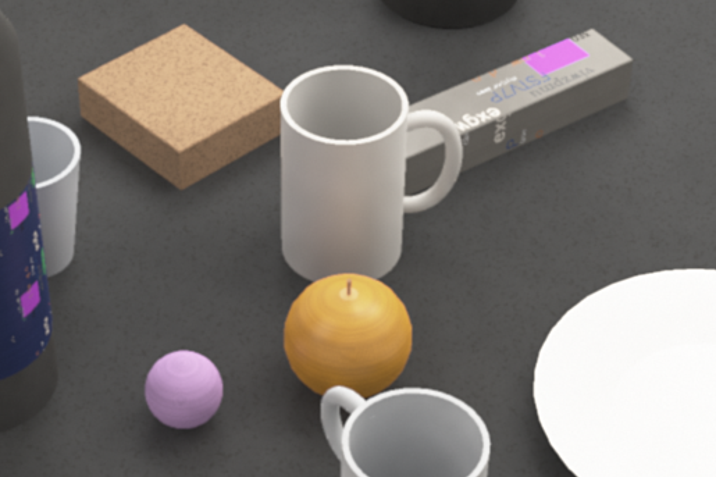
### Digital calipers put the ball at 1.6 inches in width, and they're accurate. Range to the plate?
42.2 inches.

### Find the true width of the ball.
1.6 inches.

